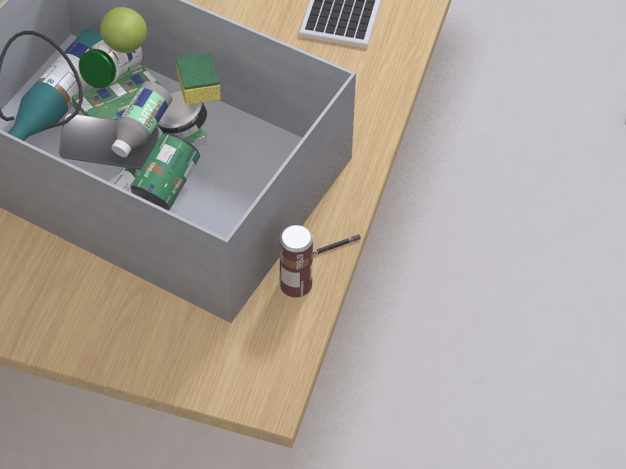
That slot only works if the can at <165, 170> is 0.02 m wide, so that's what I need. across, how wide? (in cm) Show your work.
Depth ≈ 261.9 cm
Opposite edges: (146, 159), (185, 181)
Size in pixels = sqrt((185 - 146)^2 + (181 - 159)^2) = 45 px
Focal length ≈ 1620 px
Real size = depth * size in pixels / focal length = 261.9 * 45 / 1620 = 7.3 cm
